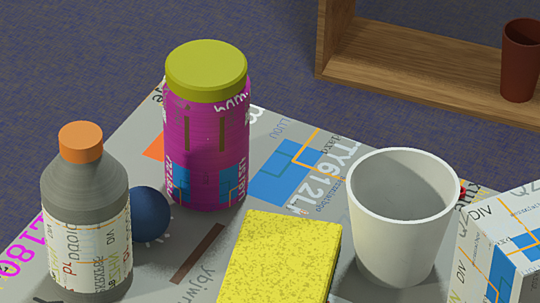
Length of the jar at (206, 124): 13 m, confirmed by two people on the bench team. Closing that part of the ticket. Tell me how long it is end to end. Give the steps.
13 m can't be right, so I'll go by the picture.
Depth ≈ 119.1 cm
Endpoints: (206, 39), (206, 211)
Size in pixels = 211 - 39 = 172 px
Focal length ≈ 1580 px
True size = depth × size in pixels / focal length = 119.1 × 172 / 1580 = 13.0 cm
